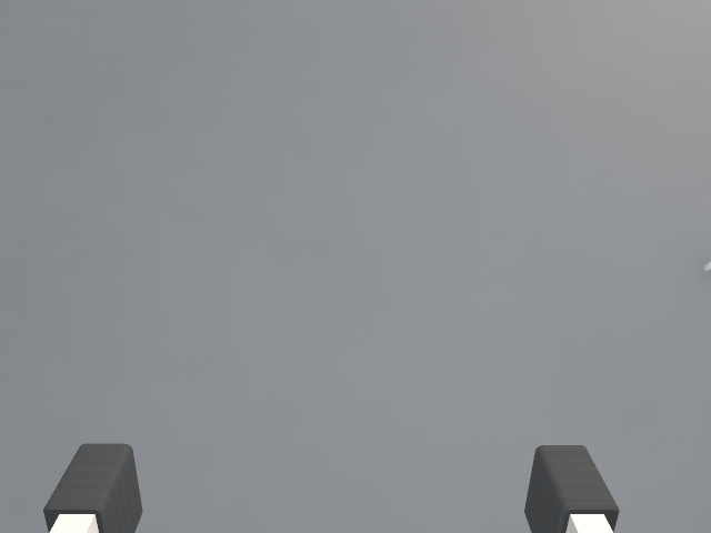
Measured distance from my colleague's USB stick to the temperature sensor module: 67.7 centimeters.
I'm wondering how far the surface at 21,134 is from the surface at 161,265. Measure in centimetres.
They're about 8.6 centimeters apart.
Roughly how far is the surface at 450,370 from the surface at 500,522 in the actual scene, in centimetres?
The distance is about 5.3 centimeters.
